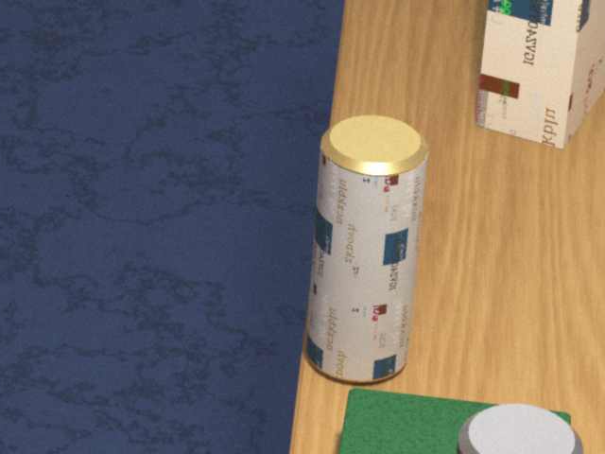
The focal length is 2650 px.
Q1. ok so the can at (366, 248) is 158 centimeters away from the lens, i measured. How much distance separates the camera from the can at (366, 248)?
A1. 158 centimeters

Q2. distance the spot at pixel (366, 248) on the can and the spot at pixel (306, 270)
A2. 154 centimeters

